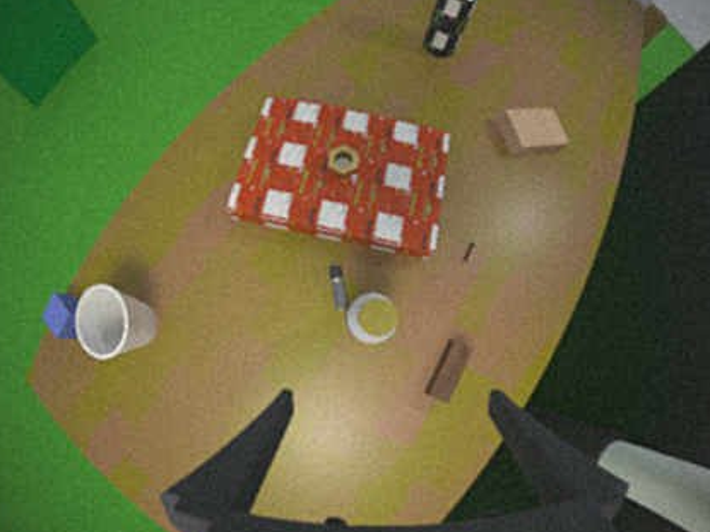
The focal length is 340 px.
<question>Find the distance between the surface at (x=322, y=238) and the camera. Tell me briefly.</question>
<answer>Close to 39.3 centimetres.</answer>
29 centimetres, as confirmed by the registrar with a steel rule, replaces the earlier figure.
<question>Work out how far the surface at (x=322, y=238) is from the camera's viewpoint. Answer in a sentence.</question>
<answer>The camera is 29 centimetres from the surface at (x=322, y=238).</answer>
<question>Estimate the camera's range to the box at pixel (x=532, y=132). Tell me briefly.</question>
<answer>Depth: 29.8 centimetres.</answer>
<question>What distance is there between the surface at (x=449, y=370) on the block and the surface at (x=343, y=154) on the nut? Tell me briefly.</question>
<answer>Straight line: 20 centimetres.</answer>
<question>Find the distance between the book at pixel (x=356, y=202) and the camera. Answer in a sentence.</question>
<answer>The camera is 27.2 centimetres from the book at pixel (x=356, y=202).</answer>
